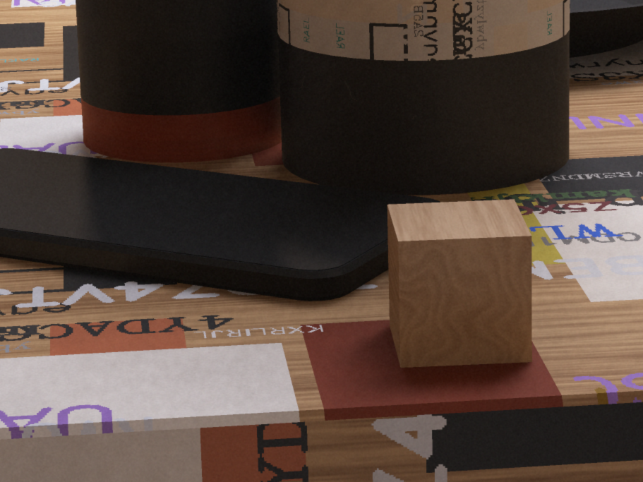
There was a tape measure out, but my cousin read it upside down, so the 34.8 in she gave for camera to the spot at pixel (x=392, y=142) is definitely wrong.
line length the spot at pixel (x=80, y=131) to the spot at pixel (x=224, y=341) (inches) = 8.6
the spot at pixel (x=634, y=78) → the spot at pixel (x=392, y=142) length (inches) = 6.4
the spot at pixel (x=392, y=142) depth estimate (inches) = 28.9
